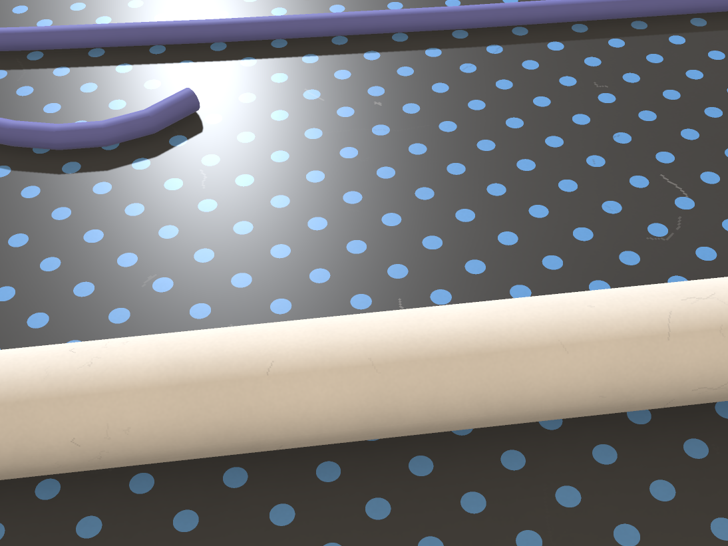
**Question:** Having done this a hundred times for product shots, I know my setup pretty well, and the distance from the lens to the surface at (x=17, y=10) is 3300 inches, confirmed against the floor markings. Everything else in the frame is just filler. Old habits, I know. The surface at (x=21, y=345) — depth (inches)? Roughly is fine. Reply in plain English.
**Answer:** Close to 9 inches.

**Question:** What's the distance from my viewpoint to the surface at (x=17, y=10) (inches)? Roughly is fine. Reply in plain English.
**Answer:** That 3300 inches doesn't fit this picture. I'd estimate 13 inches.

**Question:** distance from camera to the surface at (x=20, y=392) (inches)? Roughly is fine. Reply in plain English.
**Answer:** 7 inches, roughly.

